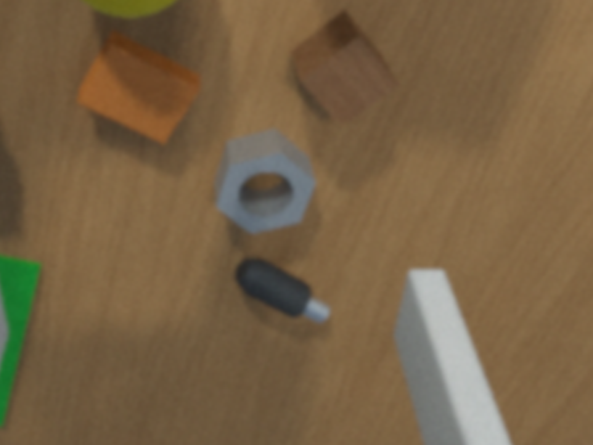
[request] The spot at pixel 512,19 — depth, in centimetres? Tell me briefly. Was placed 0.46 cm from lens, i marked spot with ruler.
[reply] That 0.46 cm doesn't fit this picture. I'd estimate 24.7 cm.
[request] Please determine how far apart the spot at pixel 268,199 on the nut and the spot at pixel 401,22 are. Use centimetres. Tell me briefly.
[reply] Estimated: 8.1 cm.
